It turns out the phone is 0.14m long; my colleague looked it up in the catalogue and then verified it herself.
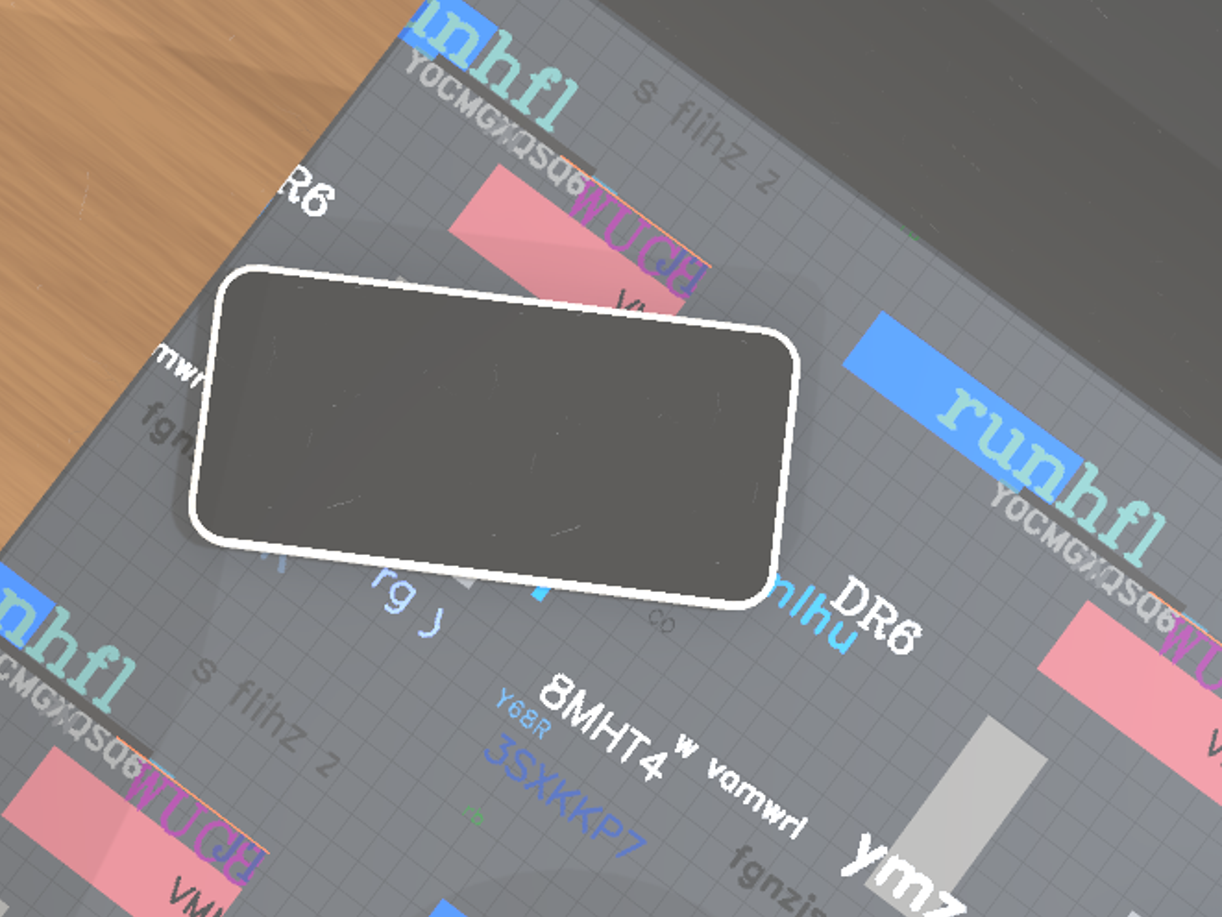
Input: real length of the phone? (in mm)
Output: 140
